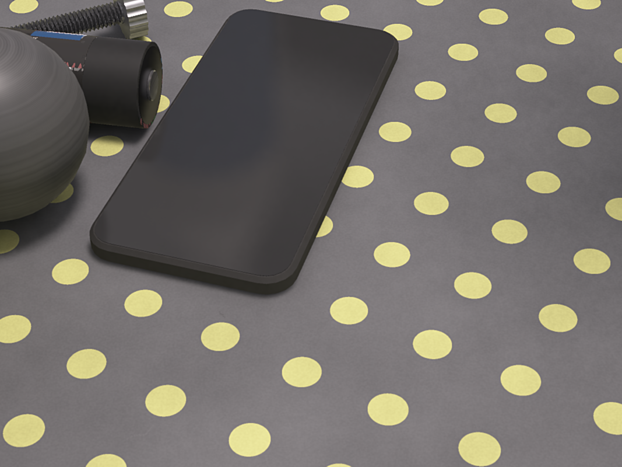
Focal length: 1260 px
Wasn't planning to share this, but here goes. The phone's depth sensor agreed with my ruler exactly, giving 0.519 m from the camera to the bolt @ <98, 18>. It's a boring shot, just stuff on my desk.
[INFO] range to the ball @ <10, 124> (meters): 0.405
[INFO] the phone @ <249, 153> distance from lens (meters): 0.461
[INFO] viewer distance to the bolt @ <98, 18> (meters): 0.519
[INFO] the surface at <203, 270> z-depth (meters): 0.419
